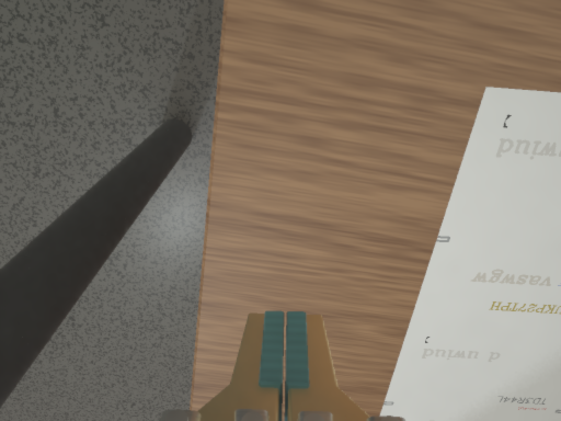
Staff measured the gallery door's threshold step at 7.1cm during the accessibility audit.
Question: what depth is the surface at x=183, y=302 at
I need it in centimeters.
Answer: 129.8

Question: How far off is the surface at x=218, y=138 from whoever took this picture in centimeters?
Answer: 17.6

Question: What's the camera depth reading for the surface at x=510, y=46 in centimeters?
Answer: 15.7

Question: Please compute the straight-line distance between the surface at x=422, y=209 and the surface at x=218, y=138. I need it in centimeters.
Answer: 11.3

